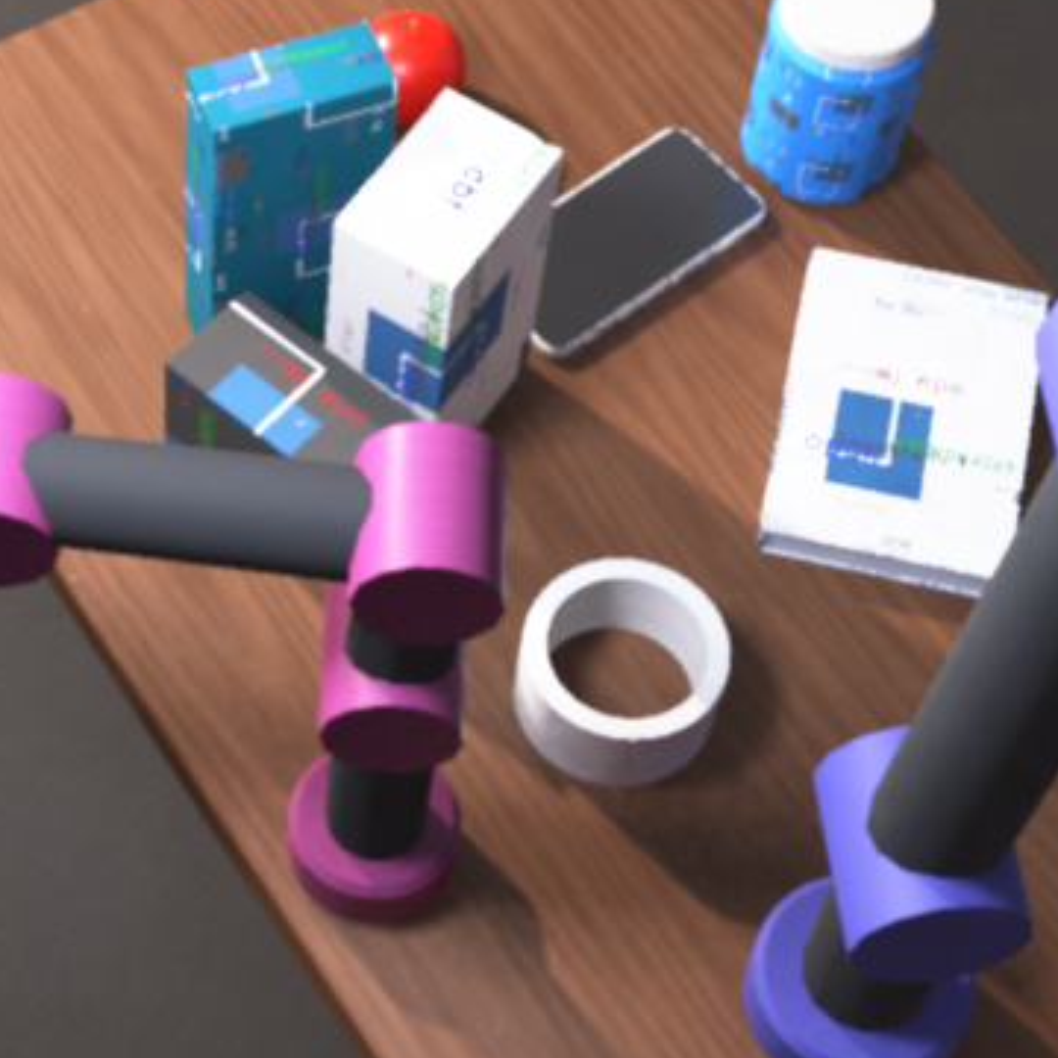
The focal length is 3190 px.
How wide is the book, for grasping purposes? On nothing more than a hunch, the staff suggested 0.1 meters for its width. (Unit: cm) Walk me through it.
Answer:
Depth ≈ 157.7 cm
Endpoints: (786, 402), (1023, 446)
Span in pixels = √((1023 − 786)² + (446 − 402)²) = 241 px
True span = depth × span in pixels / focal length = 157.7 × 241 / 3190 = 11.9 cm
